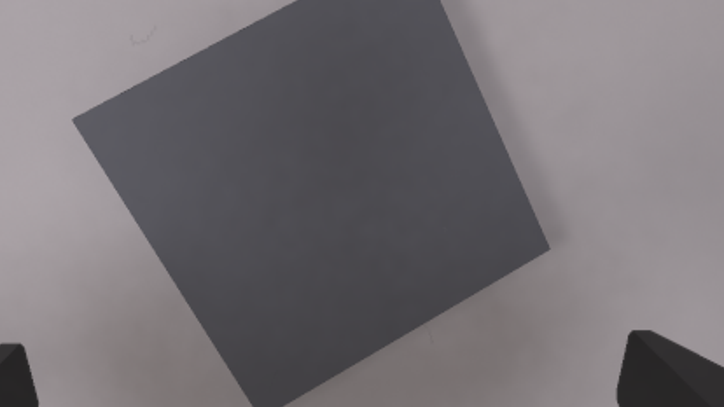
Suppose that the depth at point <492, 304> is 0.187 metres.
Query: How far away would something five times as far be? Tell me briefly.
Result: Going by the figure you gave, it's 0.935 metres.
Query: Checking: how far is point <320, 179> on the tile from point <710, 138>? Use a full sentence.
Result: A straight line from point <320, 179> on the tile to point <710, 138> would be 0.11 metres long.
